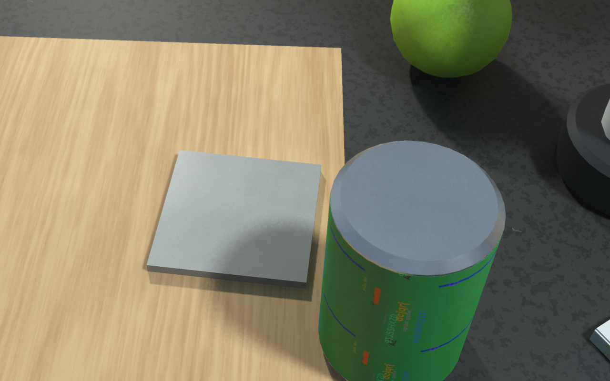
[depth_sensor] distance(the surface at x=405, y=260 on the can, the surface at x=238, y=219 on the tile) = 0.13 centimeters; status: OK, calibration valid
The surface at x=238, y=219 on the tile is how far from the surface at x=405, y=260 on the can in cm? Roughly 16.3 centimeters. The 0.13 centimeters figure must have the wrong number or unit.
